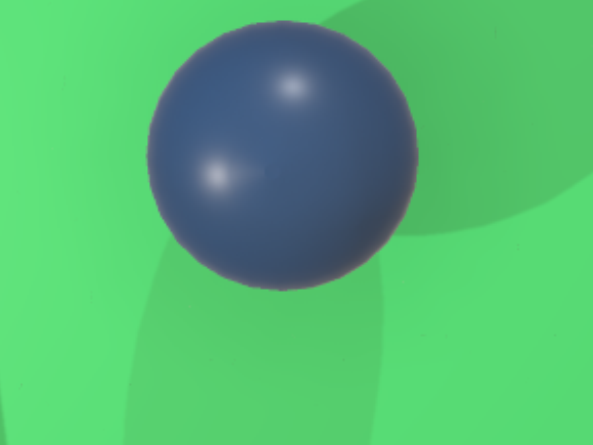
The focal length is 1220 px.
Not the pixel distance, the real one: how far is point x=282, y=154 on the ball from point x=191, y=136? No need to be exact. 0.02 meters
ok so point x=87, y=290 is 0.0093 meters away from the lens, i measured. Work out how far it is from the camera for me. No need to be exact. That 0.0093 meters doesn't fit this picture. I'd estimate 0.3 meters.
